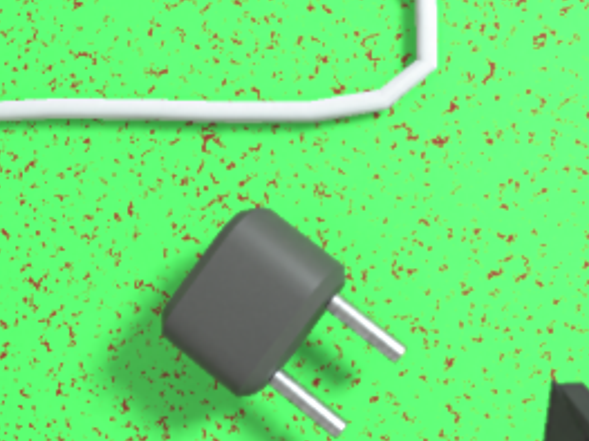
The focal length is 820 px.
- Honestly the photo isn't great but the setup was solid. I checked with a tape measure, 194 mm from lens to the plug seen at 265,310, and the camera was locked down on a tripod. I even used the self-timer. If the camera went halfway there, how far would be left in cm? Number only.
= 9.7
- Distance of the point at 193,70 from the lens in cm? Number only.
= 23.2
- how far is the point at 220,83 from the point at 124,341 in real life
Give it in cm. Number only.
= 7.8
